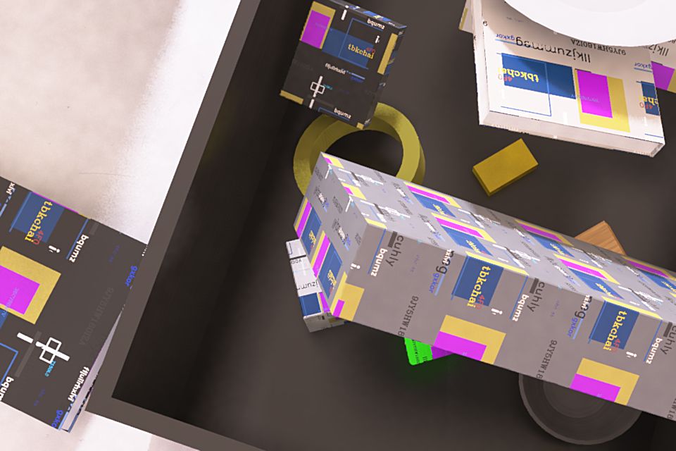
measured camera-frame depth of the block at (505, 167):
39.7 inches
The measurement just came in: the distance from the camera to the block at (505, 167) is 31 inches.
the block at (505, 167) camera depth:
31 inches
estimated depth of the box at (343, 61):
28.4 inches
